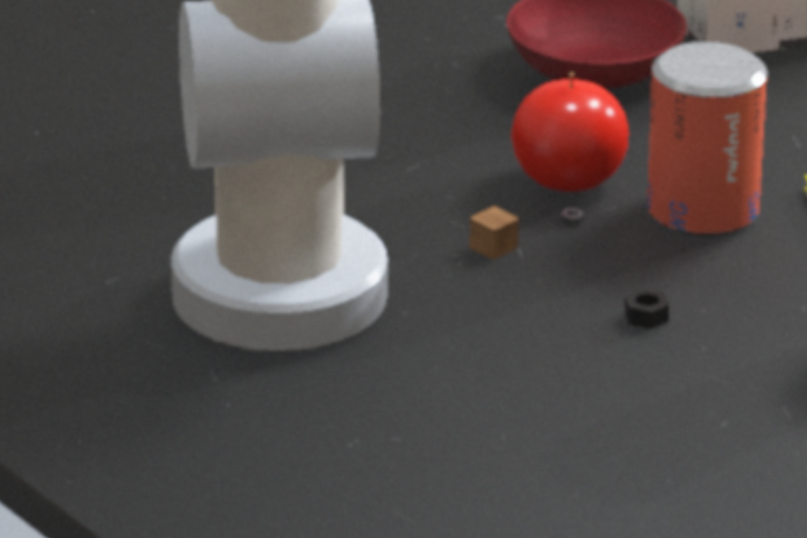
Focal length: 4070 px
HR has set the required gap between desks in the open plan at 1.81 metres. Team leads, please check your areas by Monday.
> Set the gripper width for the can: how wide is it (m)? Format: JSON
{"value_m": 0.07}
